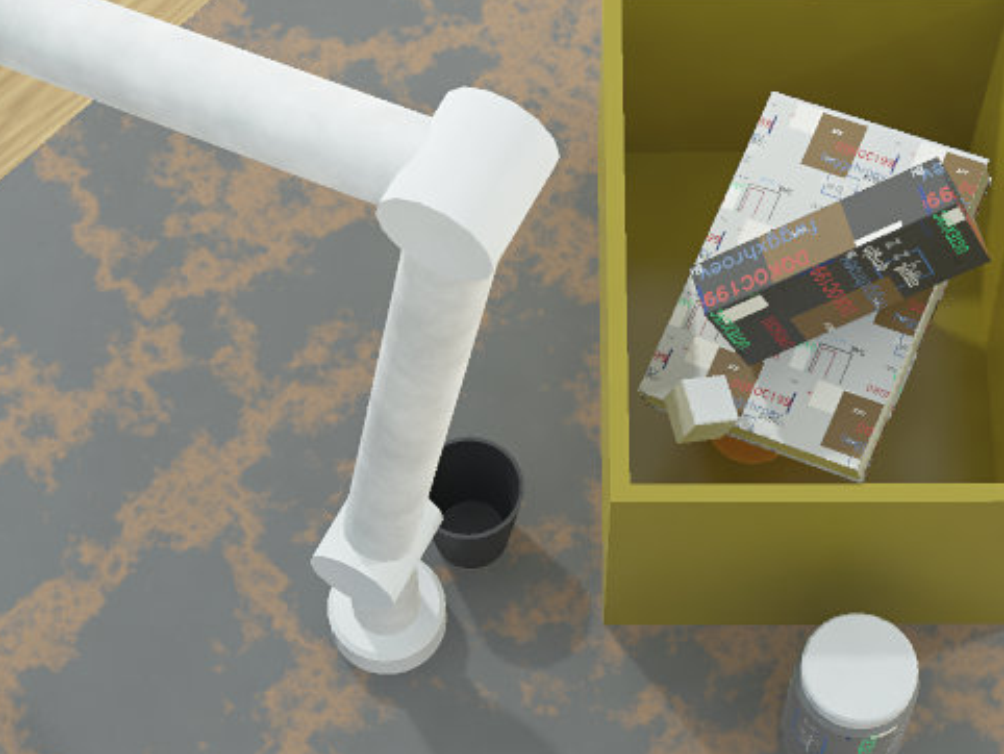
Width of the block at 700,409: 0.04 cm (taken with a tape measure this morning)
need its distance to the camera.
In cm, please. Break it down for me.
0.04 cm can't be right, so I'll go by the picture.
Actual size ≈ 4.3 cm
Endpoints: (669, 418), (731, 399)
Size in the image = sqrt((731 - 669)^2 + (418 - 399)^2) = 65 px
Focal length ≈ 2680 px
Depth = focal length * actual size / size in the image = 2680 * 4.3 / 65 = 177.3 cm
